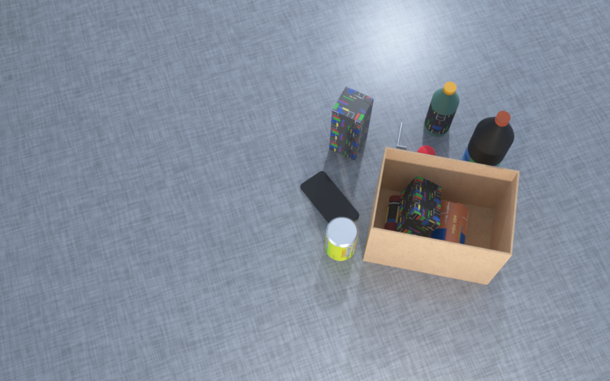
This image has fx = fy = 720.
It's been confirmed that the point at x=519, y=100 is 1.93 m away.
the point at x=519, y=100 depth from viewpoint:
1.93 m.
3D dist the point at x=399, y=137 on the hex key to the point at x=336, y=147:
0.17 m.
